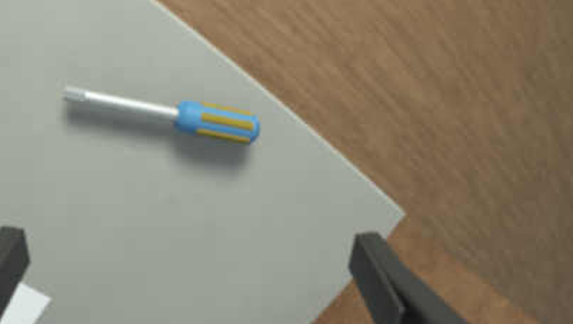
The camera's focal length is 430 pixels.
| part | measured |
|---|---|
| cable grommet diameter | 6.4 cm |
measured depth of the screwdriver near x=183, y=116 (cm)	19.1
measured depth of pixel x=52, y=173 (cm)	19
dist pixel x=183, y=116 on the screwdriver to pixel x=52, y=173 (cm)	7.3
